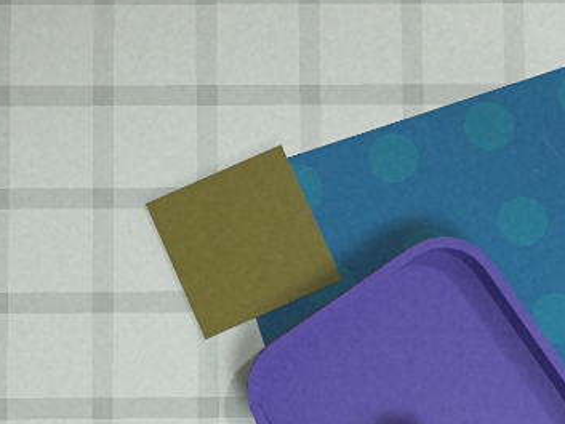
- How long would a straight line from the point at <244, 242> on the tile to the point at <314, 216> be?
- The distance is about 41 mm.
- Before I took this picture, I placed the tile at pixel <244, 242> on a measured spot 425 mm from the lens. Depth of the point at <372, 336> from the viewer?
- The camera is 420 mm from the point at <372, 336>.
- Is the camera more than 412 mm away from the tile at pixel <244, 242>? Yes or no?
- Yes
